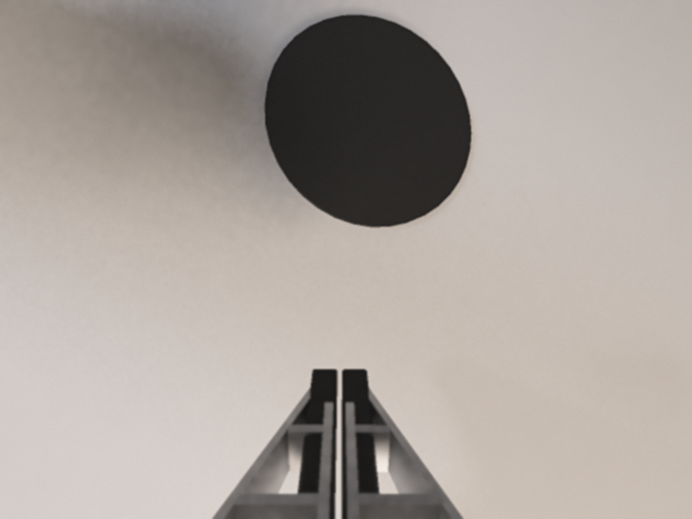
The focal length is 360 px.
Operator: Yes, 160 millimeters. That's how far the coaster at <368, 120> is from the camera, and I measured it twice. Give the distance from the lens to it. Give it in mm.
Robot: 160 mm
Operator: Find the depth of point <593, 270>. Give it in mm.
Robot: 190 mm
